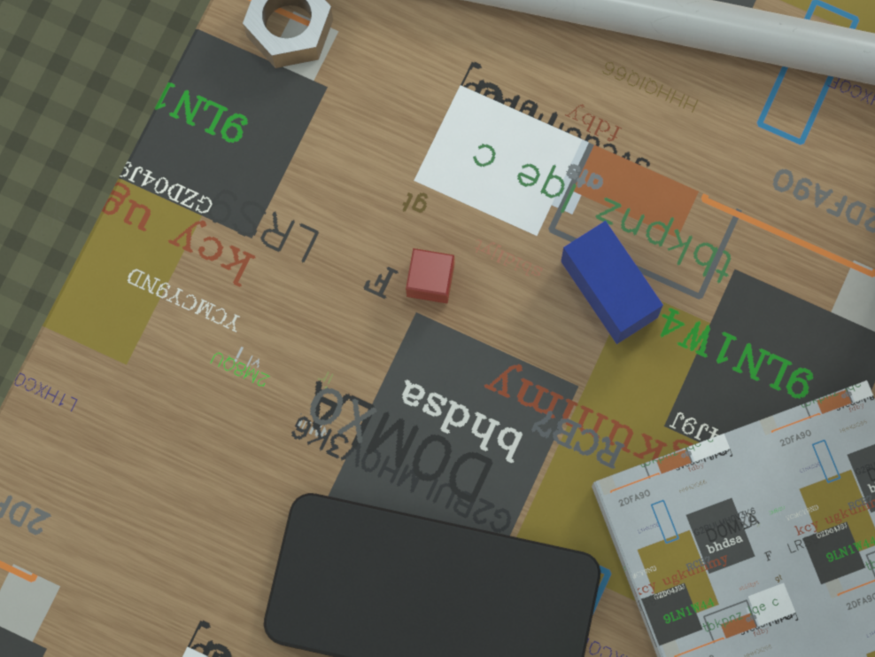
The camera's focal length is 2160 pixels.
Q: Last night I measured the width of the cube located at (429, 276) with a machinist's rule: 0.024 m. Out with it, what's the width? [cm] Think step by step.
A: Real span = 2.4 cm (your figure)
So the width is 2.4 cm.
